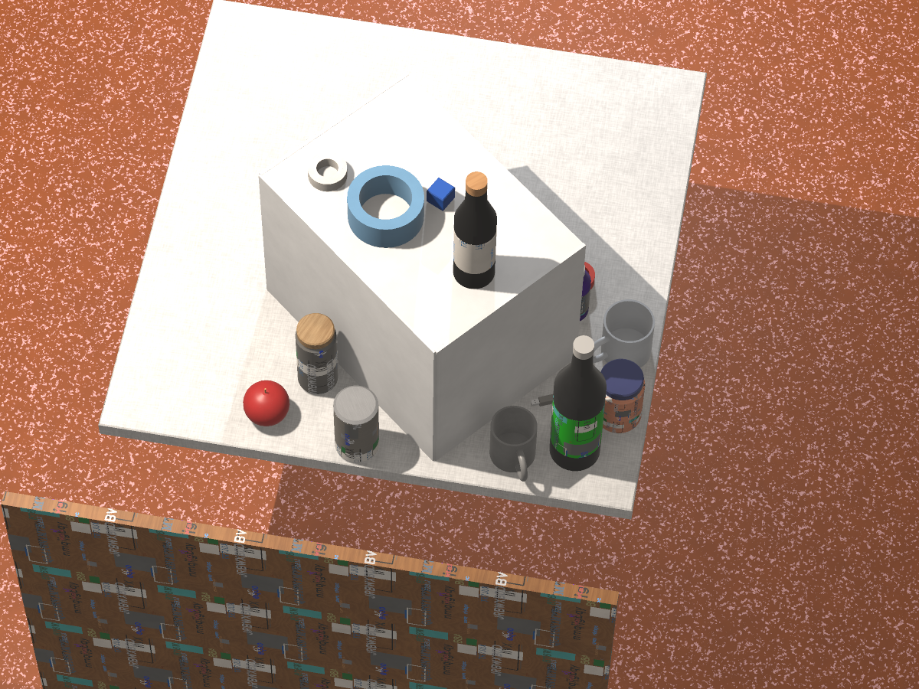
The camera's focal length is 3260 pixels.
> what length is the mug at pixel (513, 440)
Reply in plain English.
The true length of the mug at pixel (513, 440), not its pixel size, is 0.1 m.
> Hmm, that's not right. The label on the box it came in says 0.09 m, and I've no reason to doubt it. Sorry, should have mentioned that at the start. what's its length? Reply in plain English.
The span of the mug at pixel (513, 440) along its longest direction is 0.09 m.
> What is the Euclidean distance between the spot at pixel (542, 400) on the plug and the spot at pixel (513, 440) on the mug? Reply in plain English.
Going straight from the spot at pixel (542, 400) on the plug to the spot at pixel (513, 440) on the mug covers 0.07 m.
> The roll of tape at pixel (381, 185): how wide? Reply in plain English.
The width across the roll of tape at pixel (381, 185) works out to 0.1 m.
